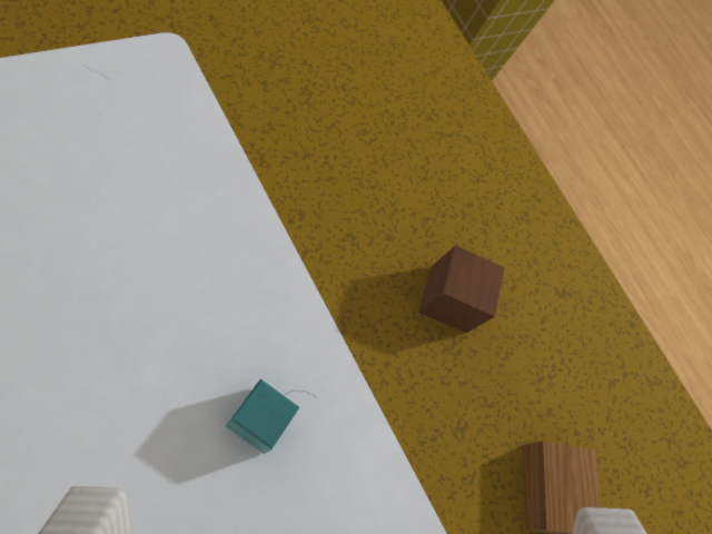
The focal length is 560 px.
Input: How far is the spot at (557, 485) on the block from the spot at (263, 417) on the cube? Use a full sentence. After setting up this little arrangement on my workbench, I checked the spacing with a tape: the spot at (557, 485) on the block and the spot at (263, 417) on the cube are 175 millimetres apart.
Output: The segment joining the spot at (557, 485) on the block and the spot at (263, 417) on the cube has a length of 175 millimetres.
